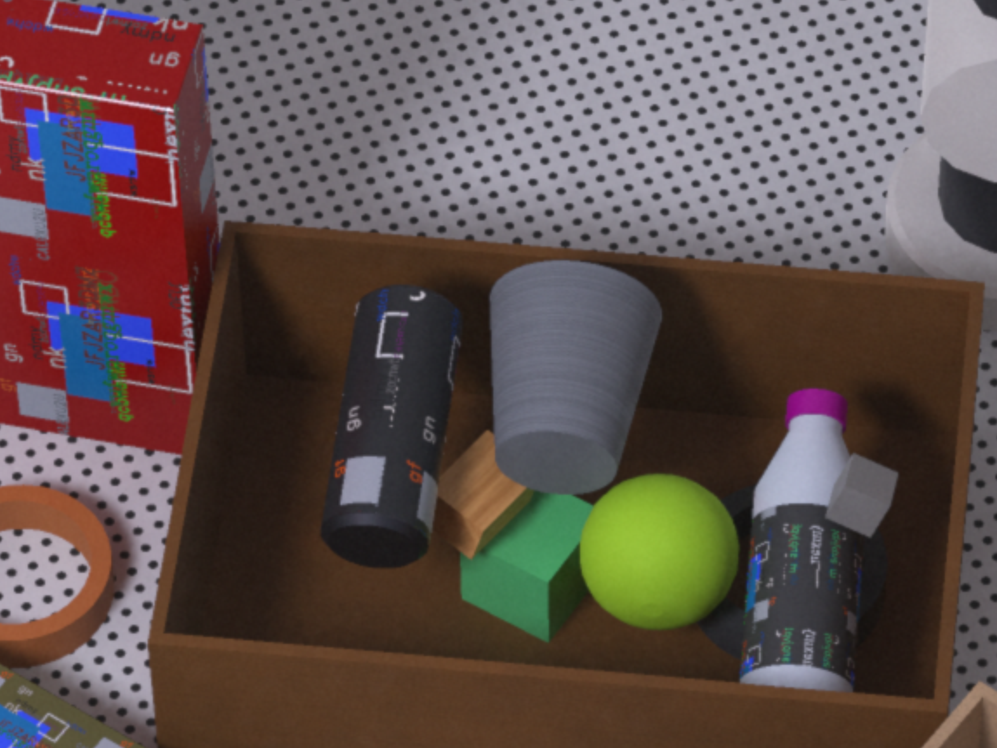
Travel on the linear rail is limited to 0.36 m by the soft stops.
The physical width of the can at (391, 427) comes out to 0.05 m.
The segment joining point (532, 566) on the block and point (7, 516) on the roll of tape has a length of 0.28 m.
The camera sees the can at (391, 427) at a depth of 3.05 m.
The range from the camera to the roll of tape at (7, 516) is 3.18 m.
